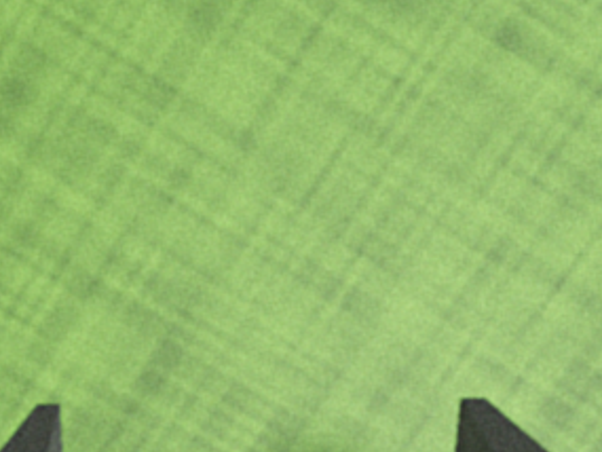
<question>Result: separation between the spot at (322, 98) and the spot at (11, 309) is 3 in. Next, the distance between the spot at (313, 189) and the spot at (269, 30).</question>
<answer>Around 1.3 in</answer>
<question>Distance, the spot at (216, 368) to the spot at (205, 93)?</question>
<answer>Around 2.3 in</answer>
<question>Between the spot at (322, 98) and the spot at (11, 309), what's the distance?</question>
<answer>3 in</answer>
